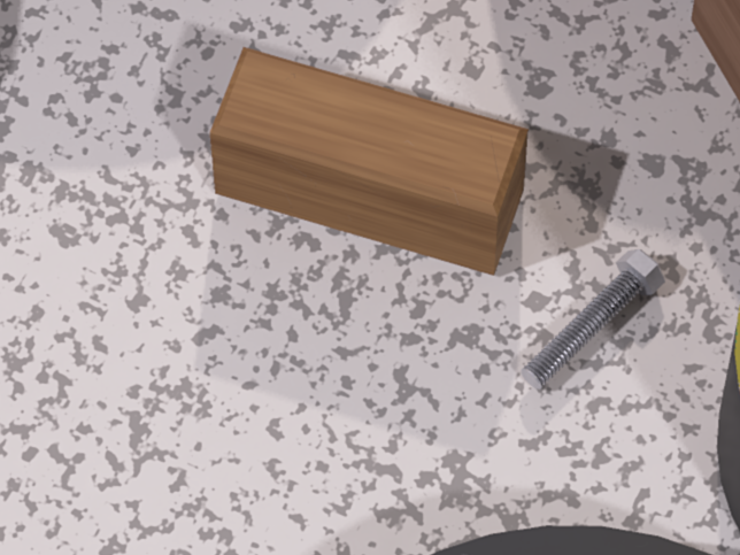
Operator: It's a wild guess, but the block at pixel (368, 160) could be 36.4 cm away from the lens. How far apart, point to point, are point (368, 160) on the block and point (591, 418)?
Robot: 6 cm
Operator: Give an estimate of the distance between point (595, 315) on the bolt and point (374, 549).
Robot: 5.8 cm
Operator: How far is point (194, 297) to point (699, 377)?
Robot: 9.1 cm
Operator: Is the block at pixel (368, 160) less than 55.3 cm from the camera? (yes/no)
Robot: No
